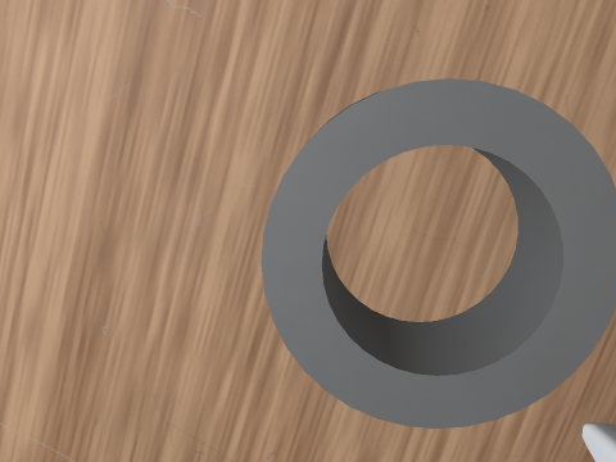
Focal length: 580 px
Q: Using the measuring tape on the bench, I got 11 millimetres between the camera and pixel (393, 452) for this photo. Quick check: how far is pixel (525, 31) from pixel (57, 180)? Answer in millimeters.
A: About 190 millimetres.
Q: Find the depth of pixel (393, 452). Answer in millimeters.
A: I think there's been a mix-up: it looks like 251 millimetres, not 11 millimetres.
